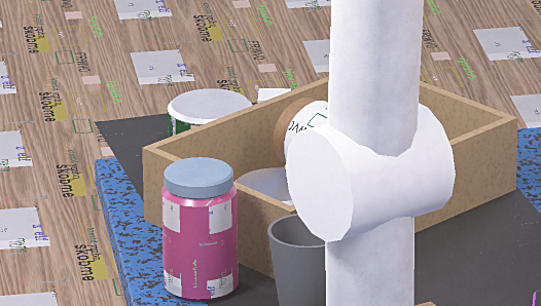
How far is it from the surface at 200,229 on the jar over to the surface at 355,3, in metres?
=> 0.36m
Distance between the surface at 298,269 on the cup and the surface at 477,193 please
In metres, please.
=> 0.31m
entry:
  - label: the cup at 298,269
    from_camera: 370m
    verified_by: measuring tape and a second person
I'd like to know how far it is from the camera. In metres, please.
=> I think there's been a mix-up: it looks like 2.97m, not 370m.
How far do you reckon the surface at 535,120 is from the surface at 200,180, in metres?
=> 2.8m
